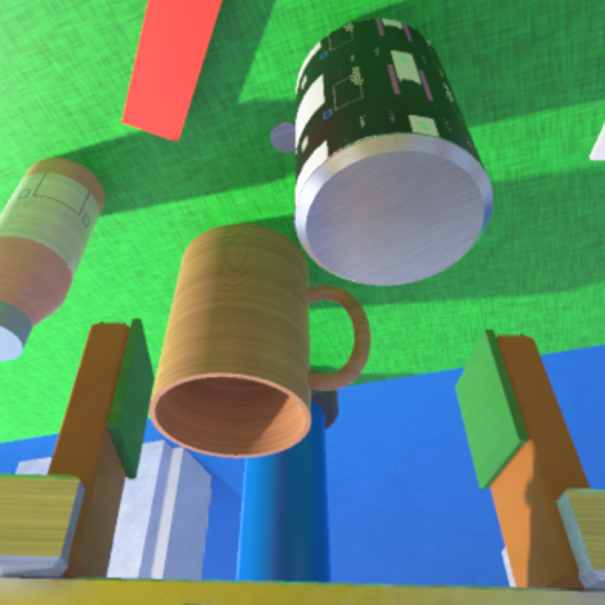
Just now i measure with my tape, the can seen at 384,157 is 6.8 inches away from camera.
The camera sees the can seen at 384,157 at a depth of 6.8 inches.
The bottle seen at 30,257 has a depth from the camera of 9.6 inches.
